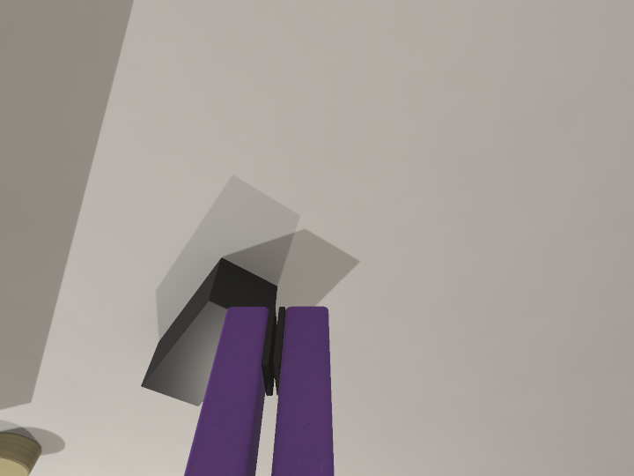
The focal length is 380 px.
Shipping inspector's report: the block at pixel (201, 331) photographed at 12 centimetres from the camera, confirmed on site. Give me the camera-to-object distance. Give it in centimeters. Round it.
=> 12 centimetres
